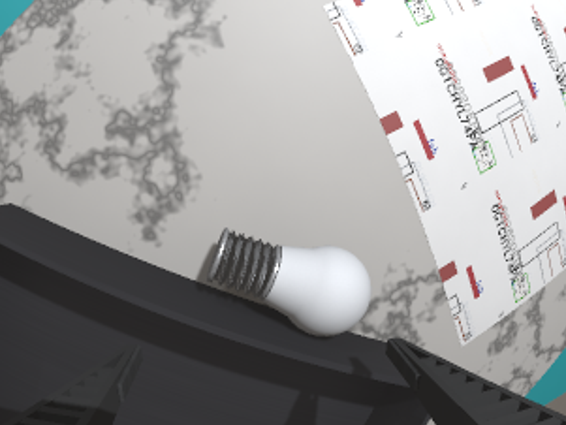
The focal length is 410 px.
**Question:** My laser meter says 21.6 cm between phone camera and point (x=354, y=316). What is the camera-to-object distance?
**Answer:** 21.6 cm from the camera.

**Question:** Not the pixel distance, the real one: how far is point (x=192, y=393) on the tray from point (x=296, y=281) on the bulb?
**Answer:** Straight line: 12 cm.

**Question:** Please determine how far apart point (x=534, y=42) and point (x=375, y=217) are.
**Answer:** 20.2 cm

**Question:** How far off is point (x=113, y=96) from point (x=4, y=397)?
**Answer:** It comes to 24.3 cm.

